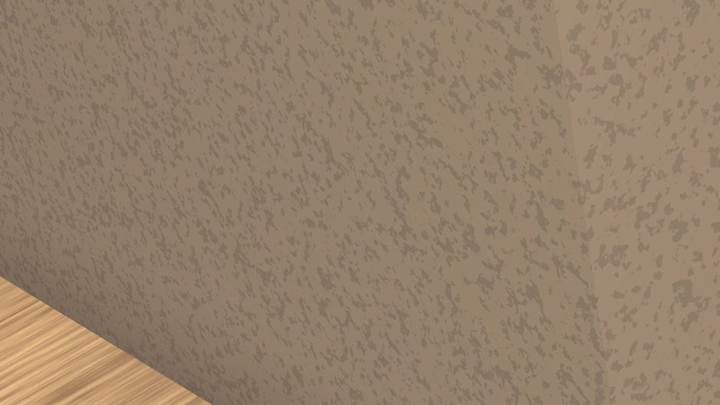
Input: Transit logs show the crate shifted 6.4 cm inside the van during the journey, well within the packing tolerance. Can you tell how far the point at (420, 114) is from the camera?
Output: 45.8 cm.
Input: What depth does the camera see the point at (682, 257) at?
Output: 44.5 cm.
